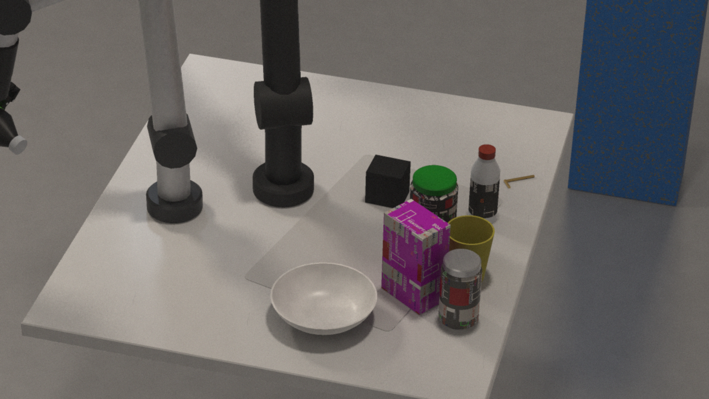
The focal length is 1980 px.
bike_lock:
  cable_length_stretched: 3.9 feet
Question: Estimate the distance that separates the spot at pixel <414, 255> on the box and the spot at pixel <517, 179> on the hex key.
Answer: 1.5 feet

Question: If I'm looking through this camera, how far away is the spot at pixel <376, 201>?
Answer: 11.6 feet

